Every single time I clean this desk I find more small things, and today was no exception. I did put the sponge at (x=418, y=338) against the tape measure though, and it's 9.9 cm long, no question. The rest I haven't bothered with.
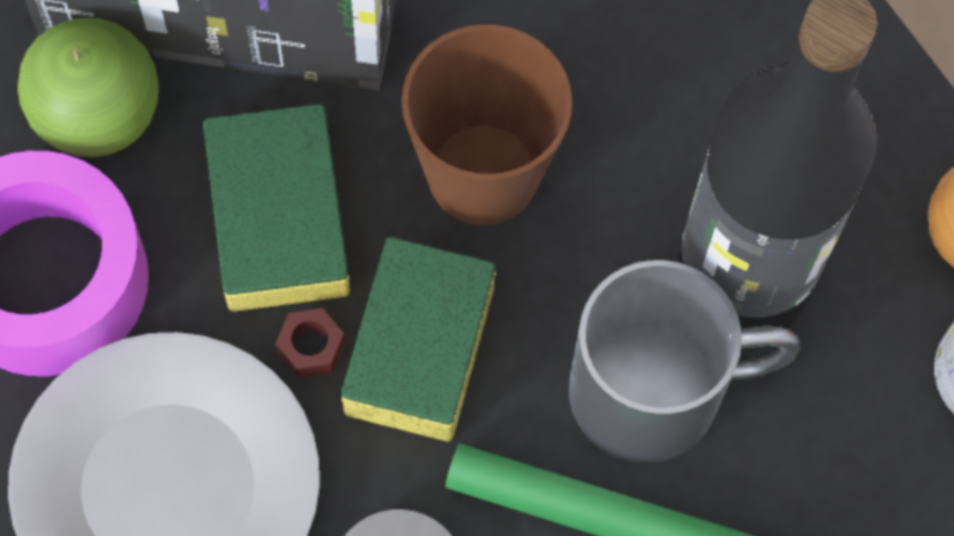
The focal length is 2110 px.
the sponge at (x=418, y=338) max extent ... 9.9 cm.
